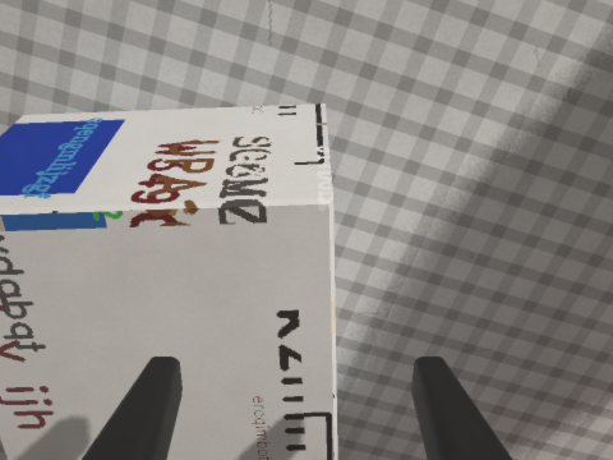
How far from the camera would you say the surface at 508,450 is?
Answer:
0.215 m
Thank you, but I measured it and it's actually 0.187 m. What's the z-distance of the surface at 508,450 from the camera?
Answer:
0.187 m
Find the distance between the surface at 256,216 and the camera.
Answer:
0.099 m
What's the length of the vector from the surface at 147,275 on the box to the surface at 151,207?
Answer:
0.012 m
